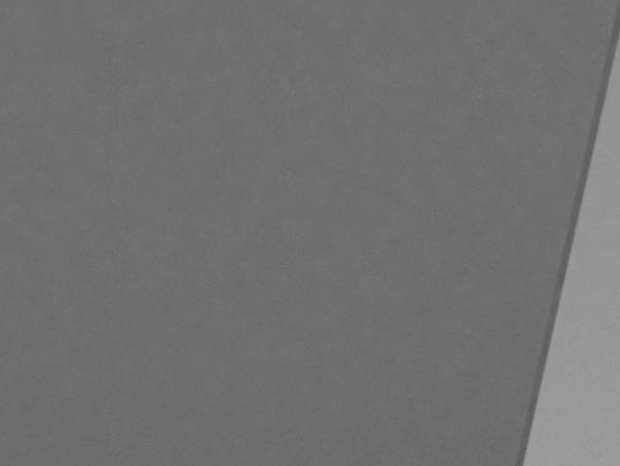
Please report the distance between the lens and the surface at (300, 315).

24.4 inches.

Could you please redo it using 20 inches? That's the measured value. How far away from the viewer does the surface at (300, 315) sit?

20 inches.

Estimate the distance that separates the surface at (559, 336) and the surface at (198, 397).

73.2 inches.

